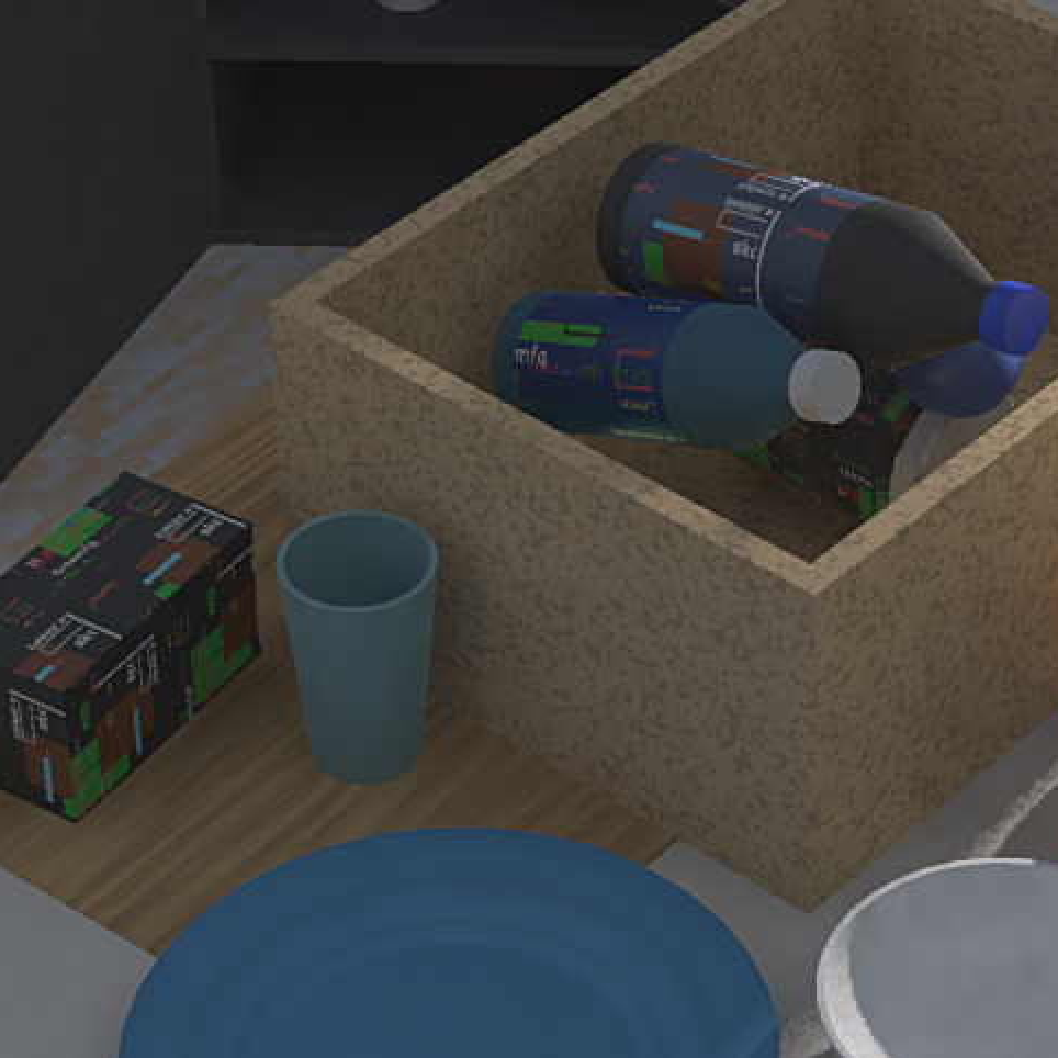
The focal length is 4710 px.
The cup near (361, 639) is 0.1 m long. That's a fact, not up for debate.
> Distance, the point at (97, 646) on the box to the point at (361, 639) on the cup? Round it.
I get 0.1 m.
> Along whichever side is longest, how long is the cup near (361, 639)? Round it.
0.1 m end to end.
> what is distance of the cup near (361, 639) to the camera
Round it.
It's 1.7 m away.
